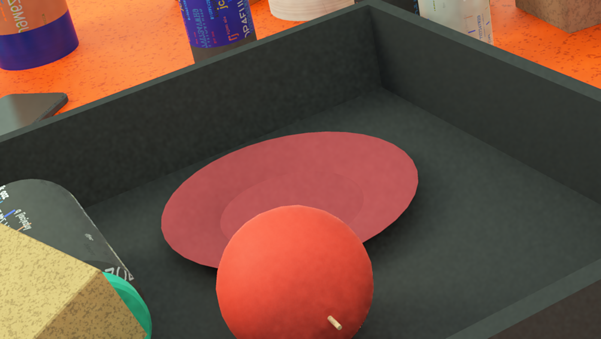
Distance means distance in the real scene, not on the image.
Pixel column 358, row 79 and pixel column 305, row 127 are 0.06 metres apart.
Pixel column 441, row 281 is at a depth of 0.58 metres.
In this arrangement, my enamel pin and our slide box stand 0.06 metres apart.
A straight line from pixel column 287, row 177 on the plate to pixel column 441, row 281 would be 0.17 metres long.
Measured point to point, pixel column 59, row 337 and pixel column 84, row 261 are 0.11 metres apart.
